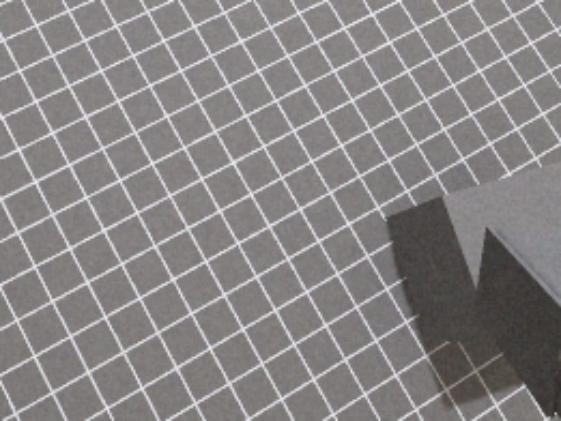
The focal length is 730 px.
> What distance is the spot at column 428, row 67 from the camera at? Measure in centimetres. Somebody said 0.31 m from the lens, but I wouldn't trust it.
32.1 centimetres
